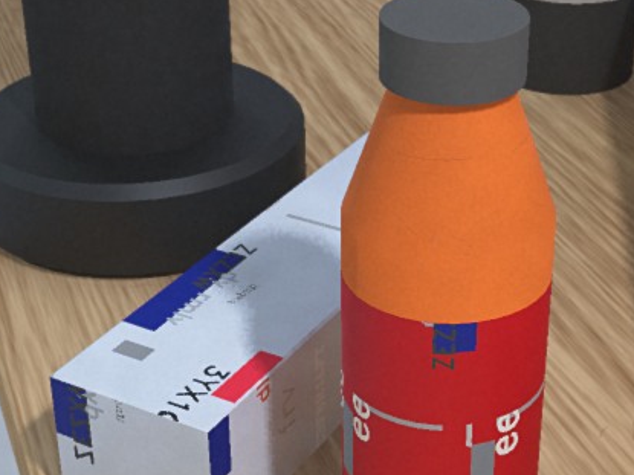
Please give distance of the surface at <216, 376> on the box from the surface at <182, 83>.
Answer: That's roughly 144 millimeters.
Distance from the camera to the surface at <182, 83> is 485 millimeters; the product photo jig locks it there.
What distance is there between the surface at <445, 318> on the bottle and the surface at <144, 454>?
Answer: It comes to 101 millimeters.
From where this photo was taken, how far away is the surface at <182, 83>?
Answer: That's 485 millimeters.
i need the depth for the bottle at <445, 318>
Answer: The camera is 304 millimeters from the bottle at <445, 318>.
